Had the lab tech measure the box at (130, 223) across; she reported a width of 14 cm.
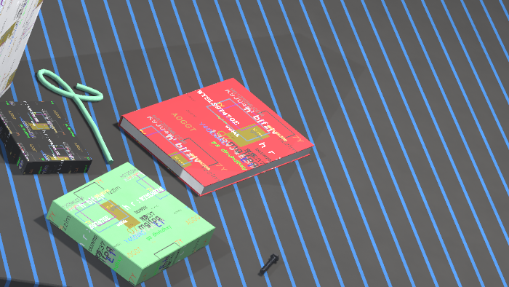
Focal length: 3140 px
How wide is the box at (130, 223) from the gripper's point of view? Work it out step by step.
Real size = 14.0 cm (as stated)
Answer: 14.0 cm
